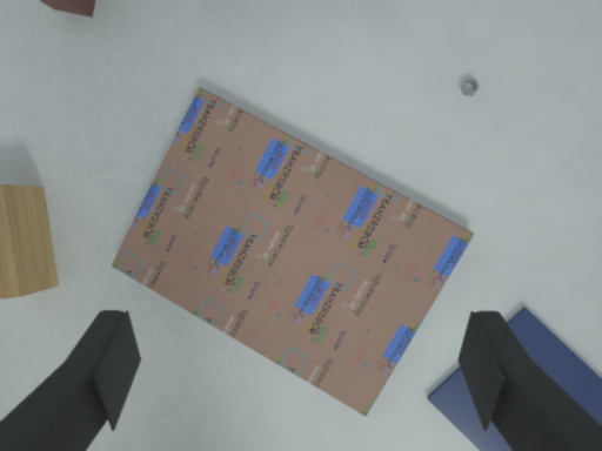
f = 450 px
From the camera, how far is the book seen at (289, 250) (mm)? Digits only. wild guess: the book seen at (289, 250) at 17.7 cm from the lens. 302
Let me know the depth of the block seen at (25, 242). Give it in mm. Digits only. 312
